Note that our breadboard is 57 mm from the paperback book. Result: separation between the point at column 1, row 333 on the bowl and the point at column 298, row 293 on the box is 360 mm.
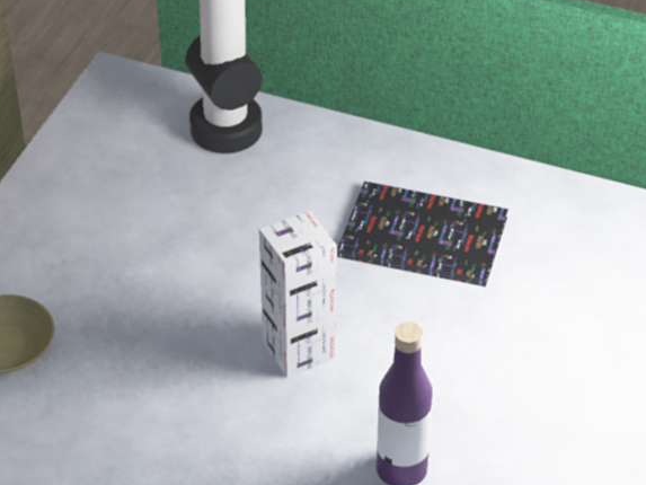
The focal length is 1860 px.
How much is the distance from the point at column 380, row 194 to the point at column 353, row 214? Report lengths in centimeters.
5 cm.

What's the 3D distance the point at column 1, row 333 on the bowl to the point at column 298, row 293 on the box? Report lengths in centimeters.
36 cm.

